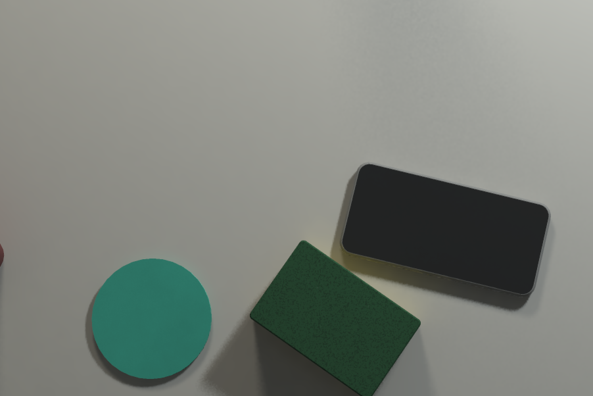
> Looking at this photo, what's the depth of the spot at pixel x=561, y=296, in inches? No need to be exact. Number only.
37
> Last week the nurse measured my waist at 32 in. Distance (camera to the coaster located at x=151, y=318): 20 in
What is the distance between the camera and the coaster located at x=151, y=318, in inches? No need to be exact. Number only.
20
